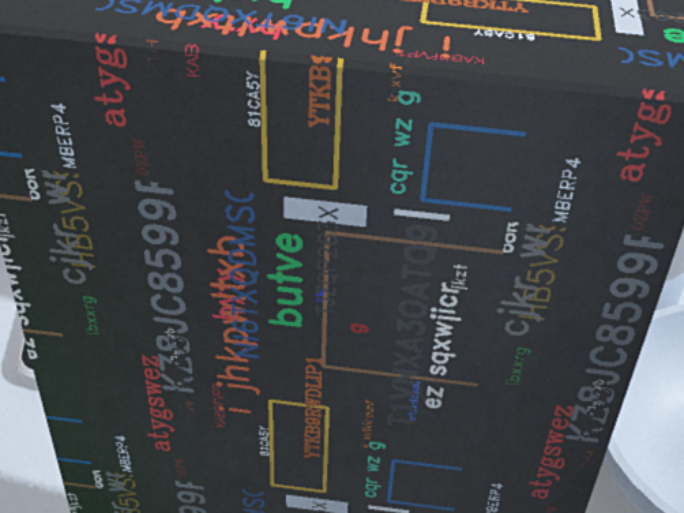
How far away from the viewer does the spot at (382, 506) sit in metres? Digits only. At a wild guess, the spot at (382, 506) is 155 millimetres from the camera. 0.175
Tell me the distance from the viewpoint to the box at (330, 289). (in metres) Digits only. 0.143
